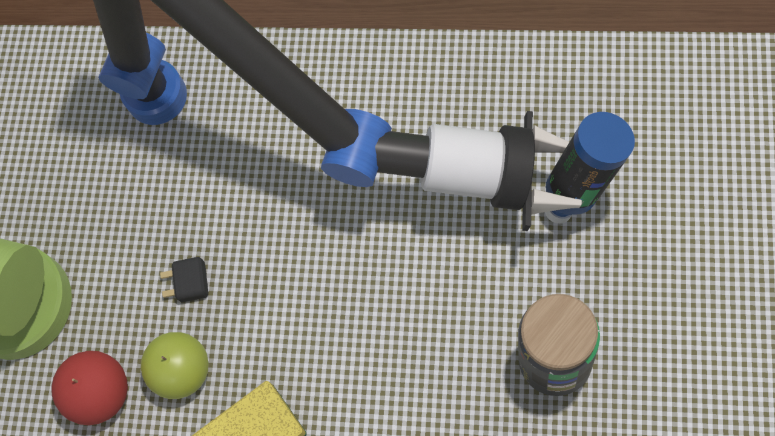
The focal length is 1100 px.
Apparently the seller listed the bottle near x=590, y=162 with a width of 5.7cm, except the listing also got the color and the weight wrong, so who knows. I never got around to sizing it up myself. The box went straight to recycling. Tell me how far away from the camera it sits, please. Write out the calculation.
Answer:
Physical size ≈ 5.4 cm
Opposite edges: (562, 154), (609, 183)
Size in the image = √((609 − 562)² + (183 − 154)²) = 55 px
Distance from the camera = focal length × physical size / size in the image = 1100 × 5.4 / 55 = 108.0 cm
